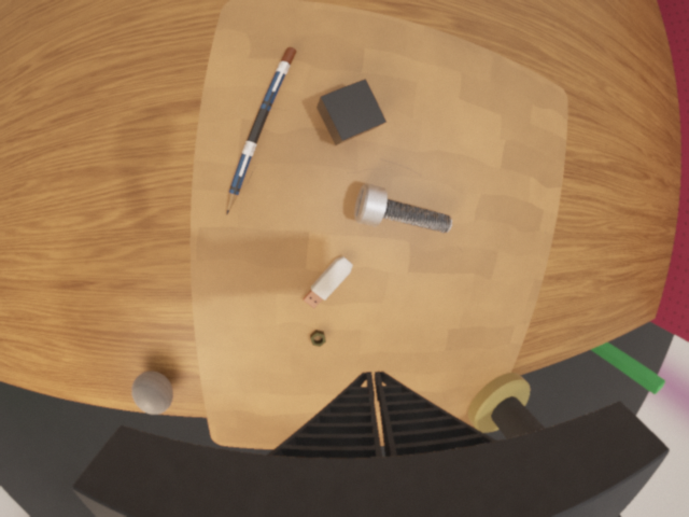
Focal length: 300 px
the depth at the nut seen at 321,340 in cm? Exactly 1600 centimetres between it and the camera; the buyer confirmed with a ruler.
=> 1600 centimetres can't be right. It looks like about 25.9 centimetres.
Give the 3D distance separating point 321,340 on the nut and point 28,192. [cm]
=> Around 33.4 centimetres, point to point.
